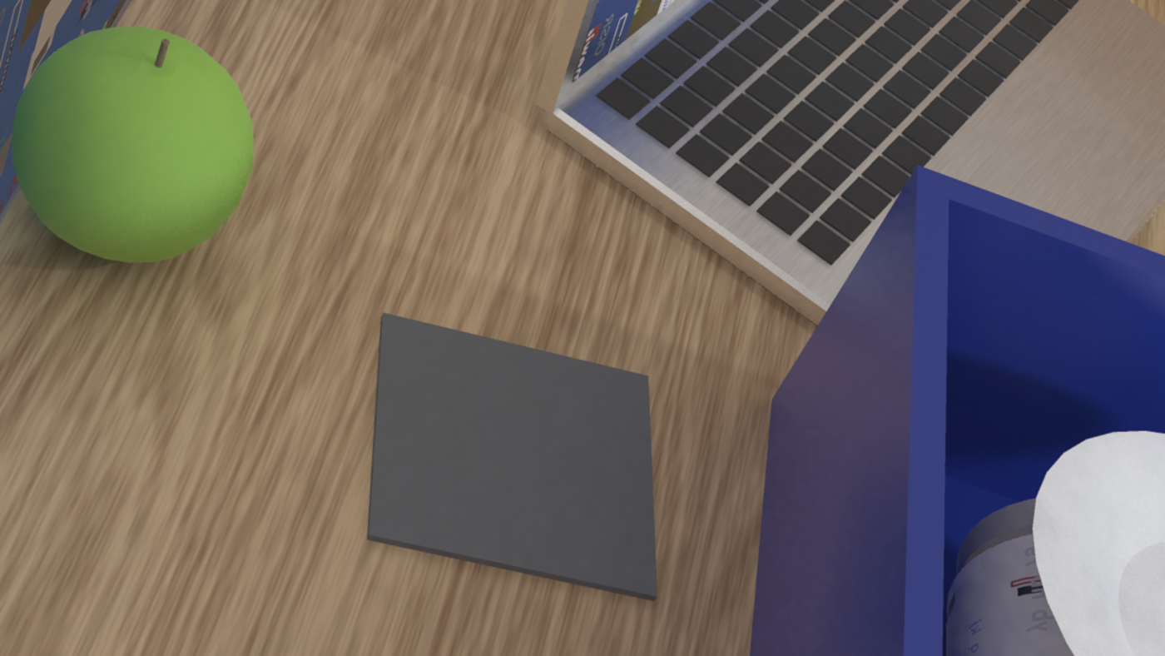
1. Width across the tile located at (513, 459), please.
roughly 97 mm
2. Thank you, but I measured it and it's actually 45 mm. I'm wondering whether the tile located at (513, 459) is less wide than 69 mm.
yep
